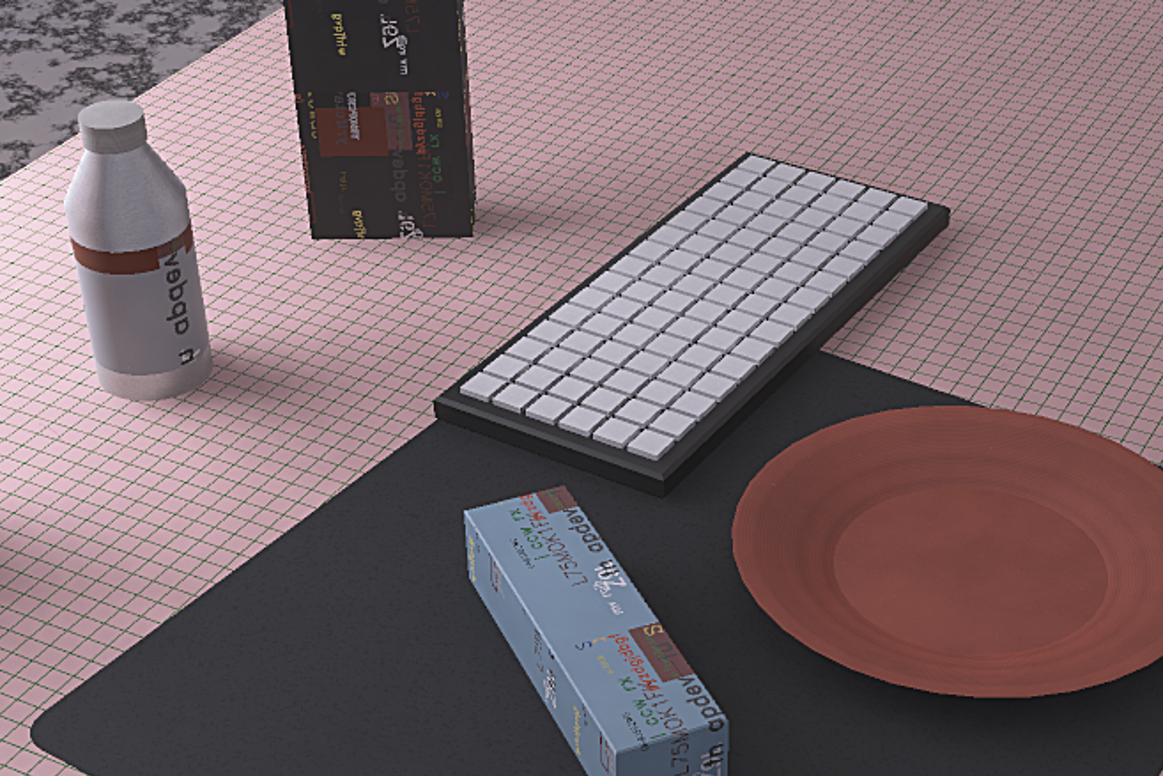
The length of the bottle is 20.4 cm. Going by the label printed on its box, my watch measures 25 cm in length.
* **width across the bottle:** 7.8 cm
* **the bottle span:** 20.4 cm
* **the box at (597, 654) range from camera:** 119.3 cm
